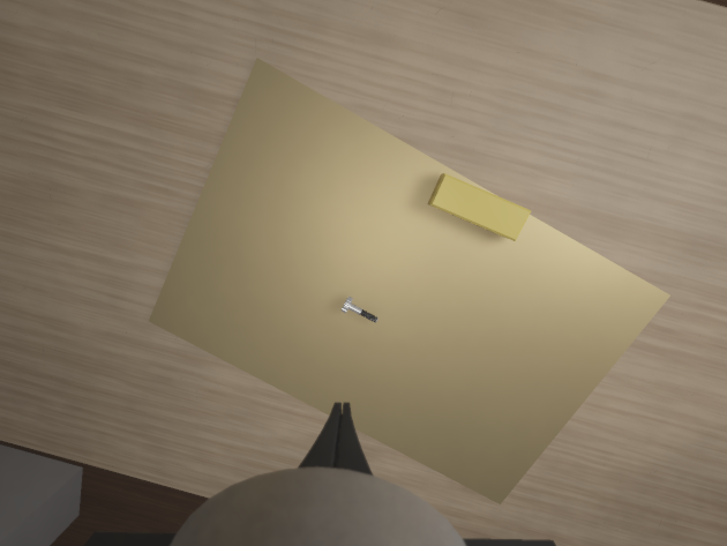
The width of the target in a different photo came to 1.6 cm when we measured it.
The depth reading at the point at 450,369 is 31 cm.
